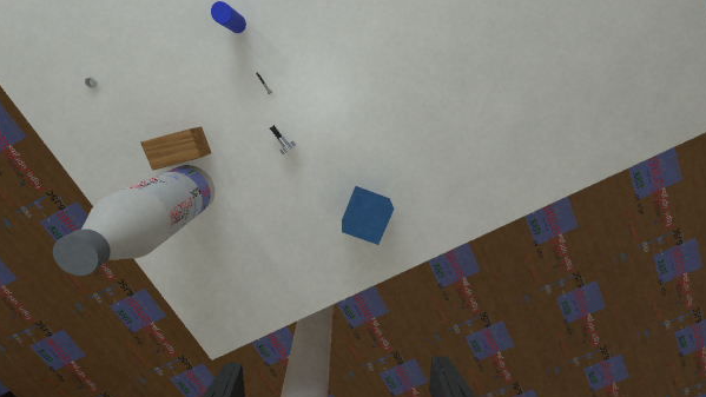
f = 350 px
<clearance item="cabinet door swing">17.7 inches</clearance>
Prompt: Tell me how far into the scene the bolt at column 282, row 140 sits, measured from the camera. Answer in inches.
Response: 15.3 inches

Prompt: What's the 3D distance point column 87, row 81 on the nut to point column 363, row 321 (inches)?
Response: 47.2 inches

